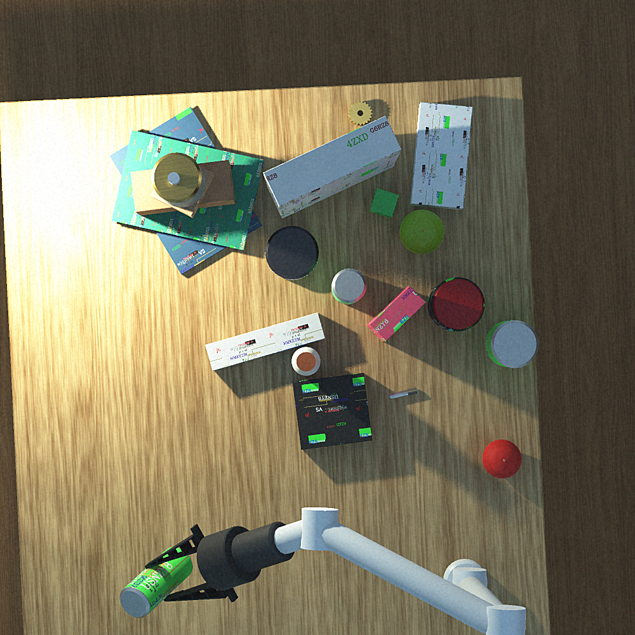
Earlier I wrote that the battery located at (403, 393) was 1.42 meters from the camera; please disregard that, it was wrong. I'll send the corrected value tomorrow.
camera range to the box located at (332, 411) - 3.1 meters
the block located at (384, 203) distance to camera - 3.1 meters
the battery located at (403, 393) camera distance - 3.12 meters
